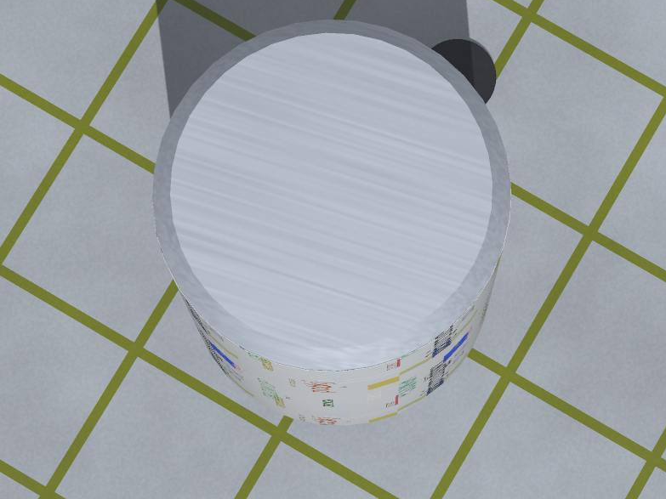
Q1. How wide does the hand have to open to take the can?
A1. 73 mm

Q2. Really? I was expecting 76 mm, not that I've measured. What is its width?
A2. 73 mm

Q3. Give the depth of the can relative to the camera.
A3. 514 mm

